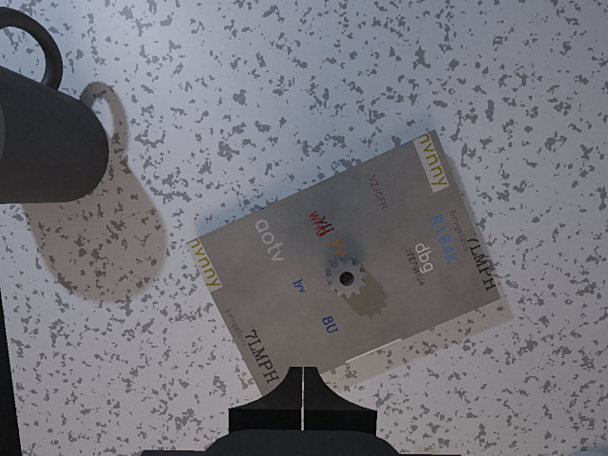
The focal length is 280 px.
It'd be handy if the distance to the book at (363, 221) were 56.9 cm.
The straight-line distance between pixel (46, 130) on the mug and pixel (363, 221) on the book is 22.2 cm.
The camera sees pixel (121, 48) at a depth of 22.7 cm.
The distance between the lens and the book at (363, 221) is 21.7 cm.
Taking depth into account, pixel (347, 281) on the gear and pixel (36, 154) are 22.1 cm apart.
